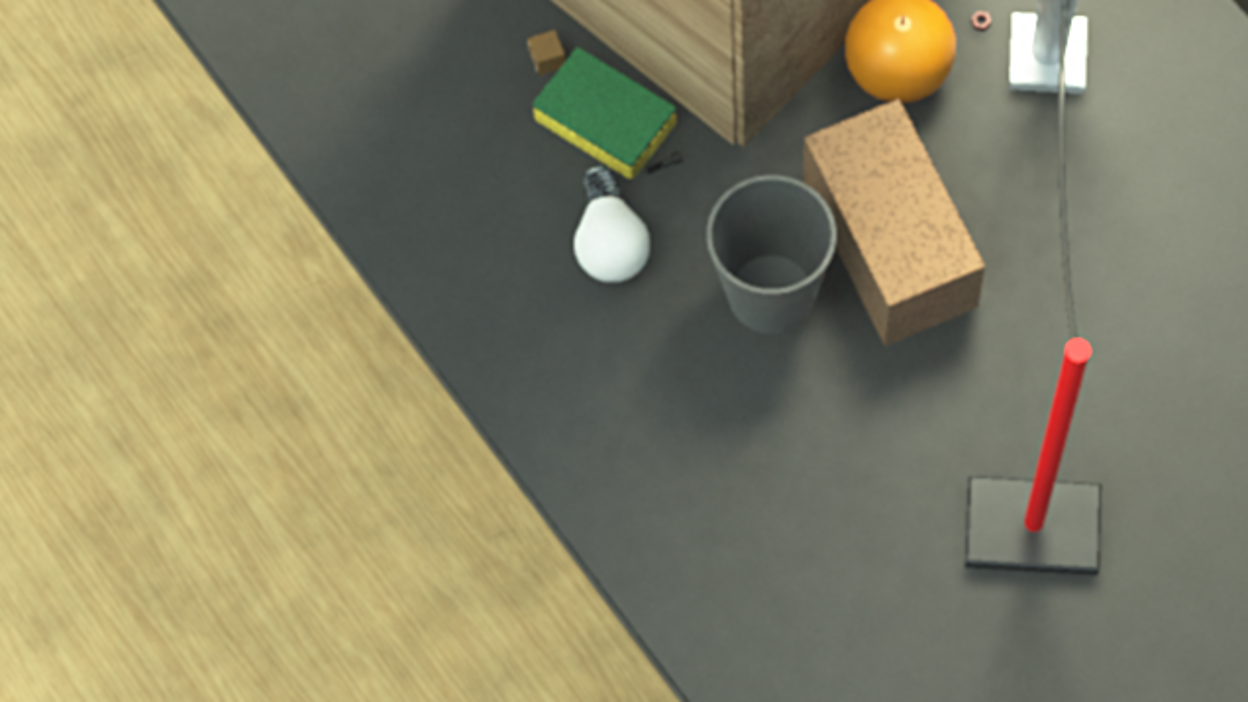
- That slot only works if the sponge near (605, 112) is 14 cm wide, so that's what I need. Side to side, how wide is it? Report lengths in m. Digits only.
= 0.07
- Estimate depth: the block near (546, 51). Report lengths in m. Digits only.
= 2.29
